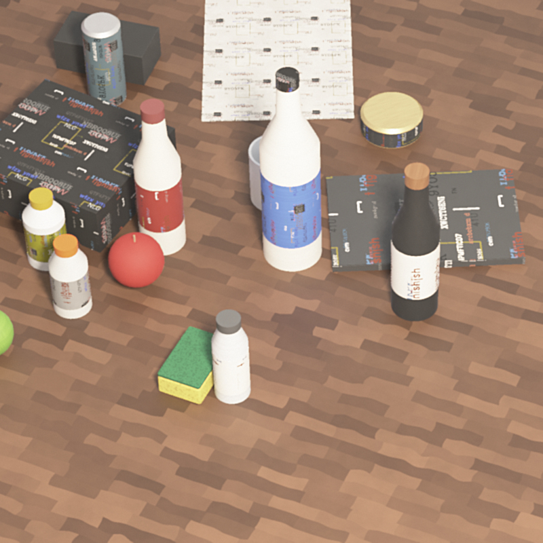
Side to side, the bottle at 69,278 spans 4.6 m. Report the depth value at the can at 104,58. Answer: 3.38 m
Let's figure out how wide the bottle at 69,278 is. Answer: Roughly 0.05 m. The 4.6 m figure must have the wrong number or unit.
